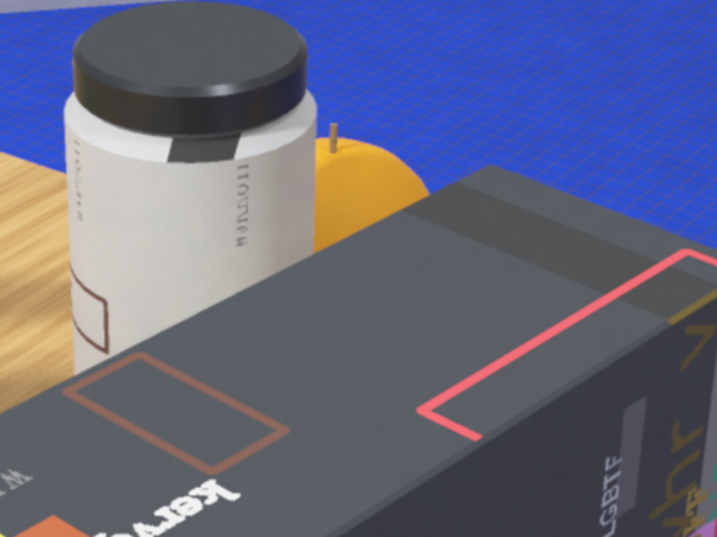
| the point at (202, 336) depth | 357mm. |
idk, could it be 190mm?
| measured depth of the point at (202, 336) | 357mm. |
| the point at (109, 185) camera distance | 580mm. |
